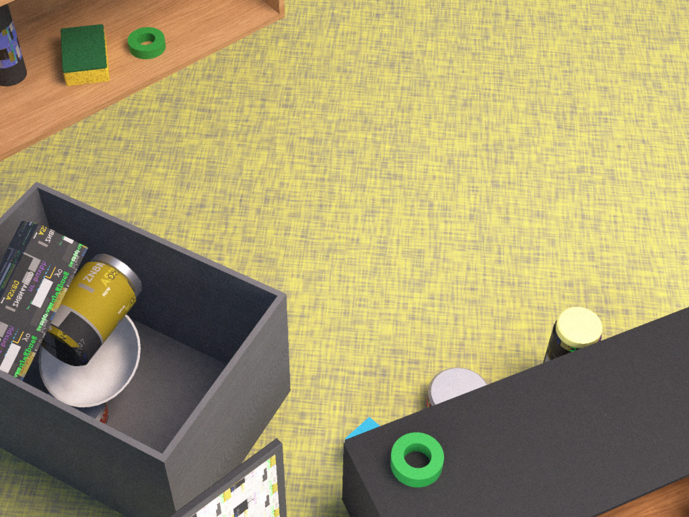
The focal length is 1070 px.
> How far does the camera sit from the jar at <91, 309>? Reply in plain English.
That's 1.32m.
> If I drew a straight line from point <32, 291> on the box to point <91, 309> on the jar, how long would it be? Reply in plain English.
0.09m
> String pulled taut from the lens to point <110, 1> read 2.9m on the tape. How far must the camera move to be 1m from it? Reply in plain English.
That comes to 1.9m.
